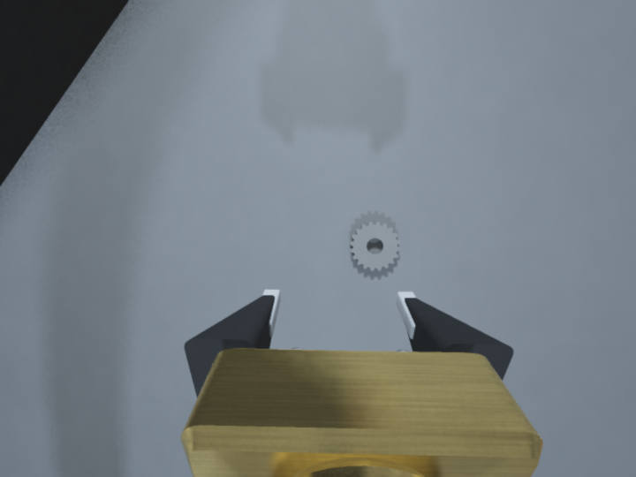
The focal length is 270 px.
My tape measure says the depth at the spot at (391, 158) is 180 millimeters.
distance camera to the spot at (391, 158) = 180 millimeters
